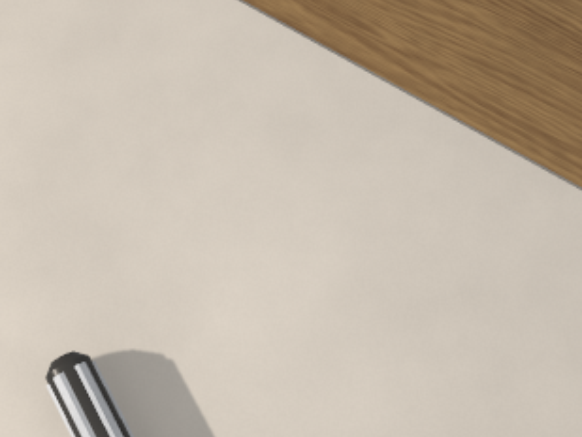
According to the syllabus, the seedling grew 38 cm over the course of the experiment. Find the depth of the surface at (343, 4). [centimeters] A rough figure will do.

133 cm.

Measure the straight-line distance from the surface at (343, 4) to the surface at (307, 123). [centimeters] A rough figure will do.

111 cm.

